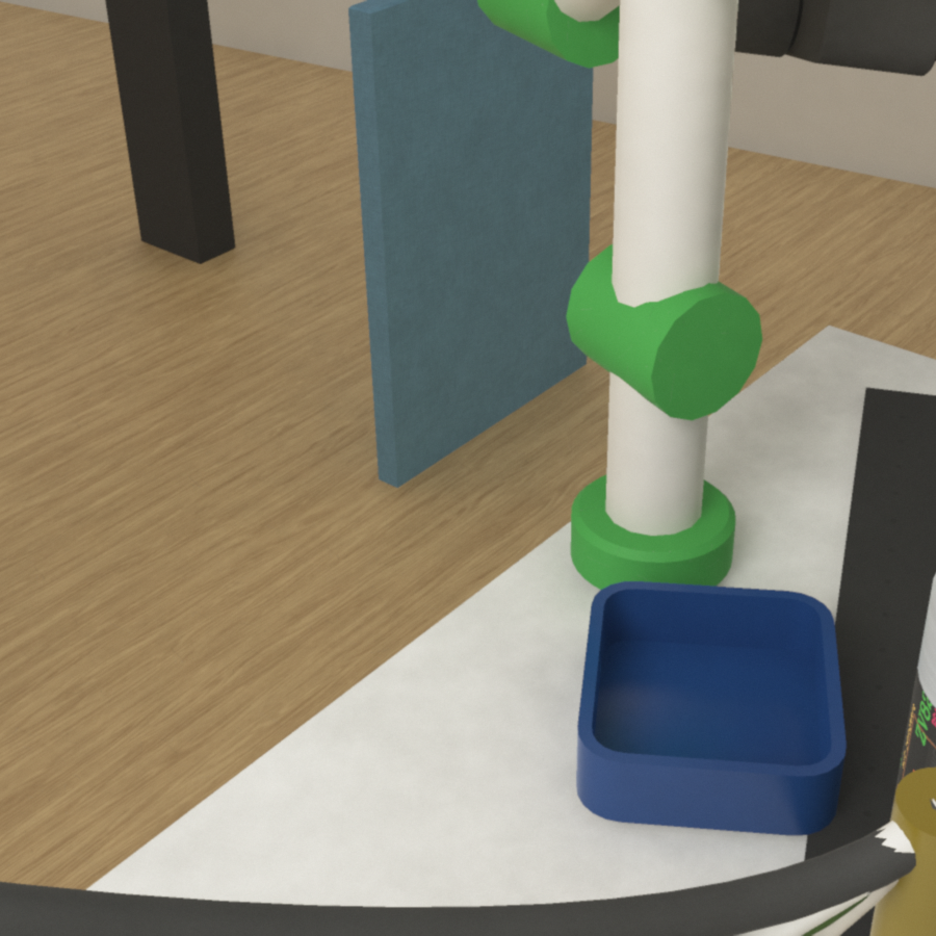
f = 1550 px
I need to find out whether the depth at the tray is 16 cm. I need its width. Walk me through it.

Depth ≈ 71.6 cm
Endpoints: (580, 696), (843, 717)
Span in the image = sqrt((843 - 580)^2 + (717 - 696)^2) = 264 px
Real span = depth * span in the image / focal length = 71.6 * 264 / 1550 = 12.2 cm
